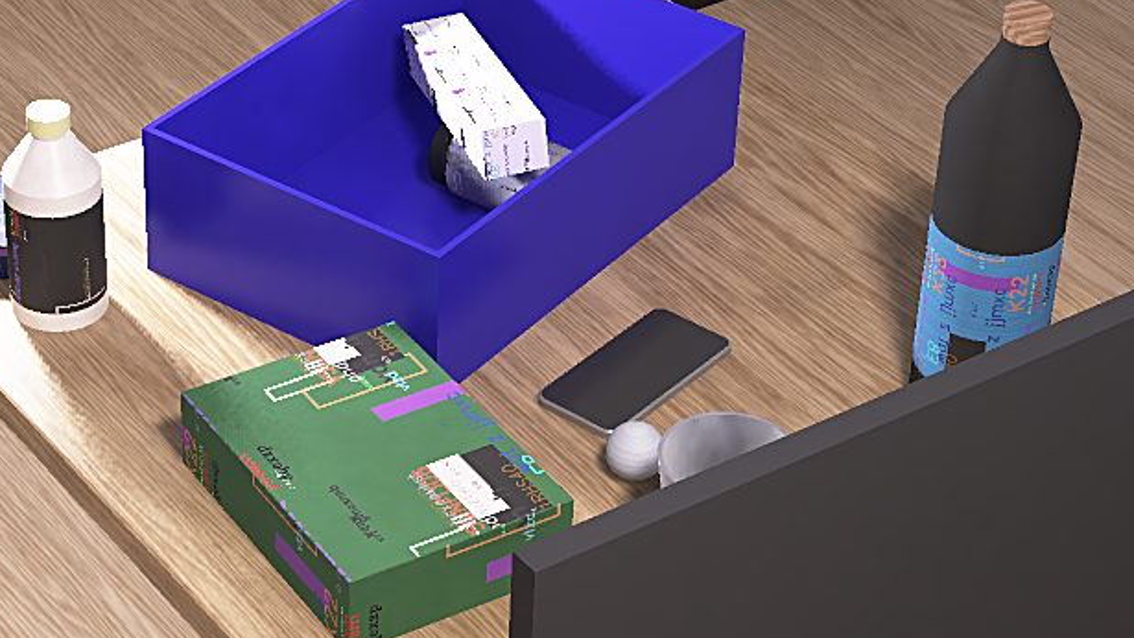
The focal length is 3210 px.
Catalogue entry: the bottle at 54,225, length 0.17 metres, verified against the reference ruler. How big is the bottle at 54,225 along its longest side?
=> 0.17 metres
